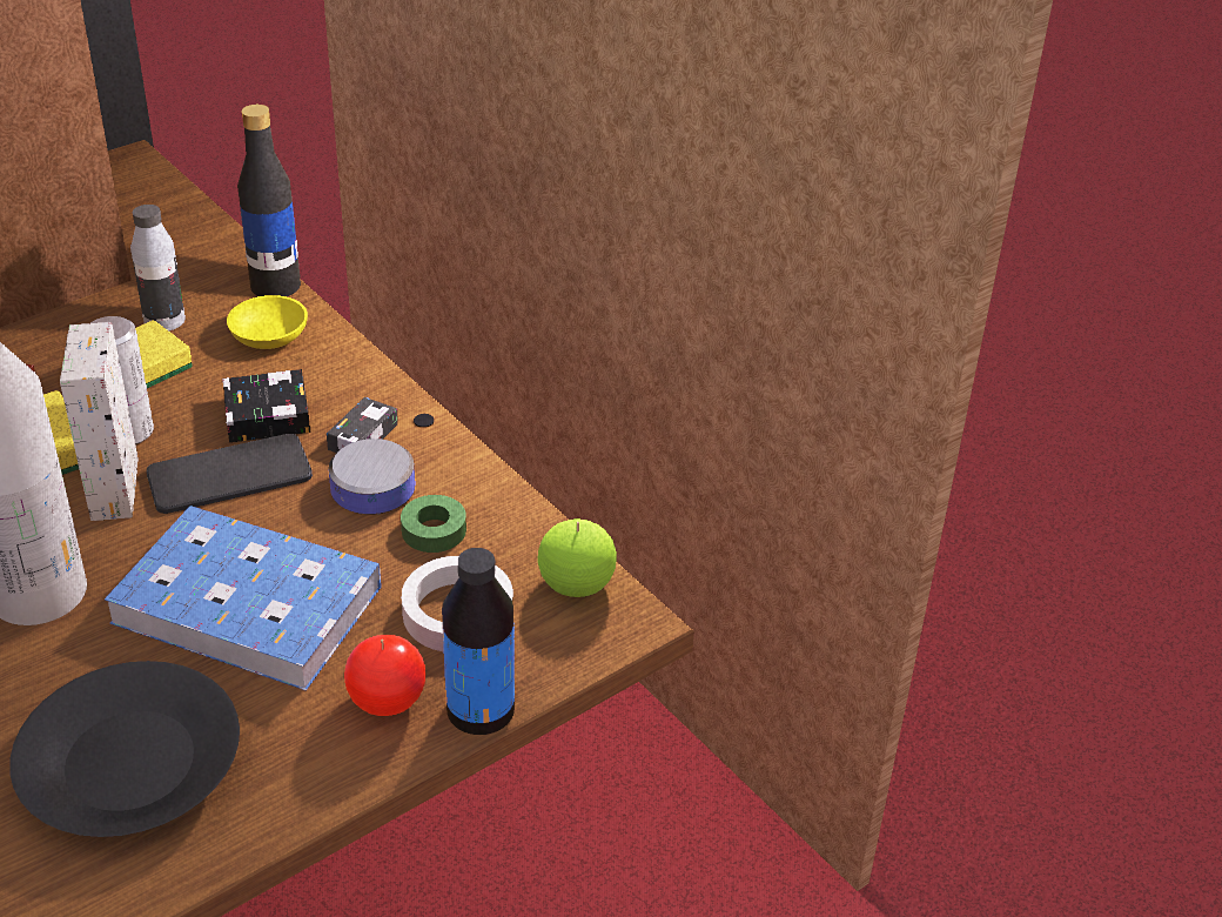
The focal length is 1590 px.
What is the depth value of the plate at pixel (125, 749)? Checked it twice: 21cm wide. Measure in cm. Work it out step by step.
True size: about 21.0 cm (from the question)
Opposite edges: (13, 785), (235, 711)
Apparent size = sqrt((235 - 13)^2 + (785 - 711)^2) = 234 px
Depth = focal length * true size / apparent size = 1590 * 21.0 / 234 = 142.7 cm
